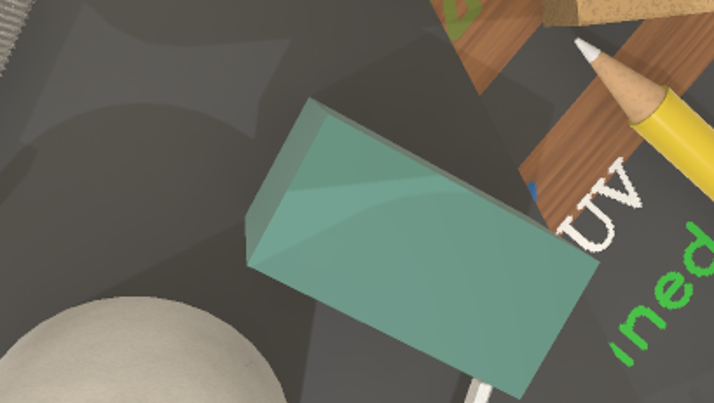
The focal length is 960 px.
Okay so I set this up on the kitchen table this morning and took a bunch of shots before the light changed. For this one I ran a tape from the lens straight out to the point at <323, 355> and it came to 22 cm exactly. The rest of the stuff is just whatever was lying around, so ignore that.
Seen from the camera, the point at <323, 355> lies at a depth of 22 cm.
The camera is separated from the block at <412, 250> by 17 cm.
